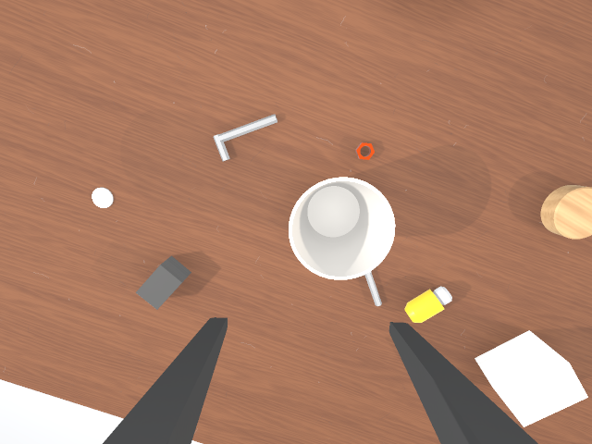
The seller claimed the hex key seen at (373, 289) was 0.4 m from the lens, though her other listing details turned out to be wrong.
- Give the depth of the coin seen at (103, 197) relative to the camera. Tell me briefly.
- Roughly 0.336 m.
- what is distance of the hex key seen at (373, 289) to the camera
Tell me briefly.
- Depth: 0.347 m.
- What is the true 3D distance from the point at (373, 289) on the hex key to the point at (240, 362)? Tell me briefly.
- Around 0.185 m, point to point.
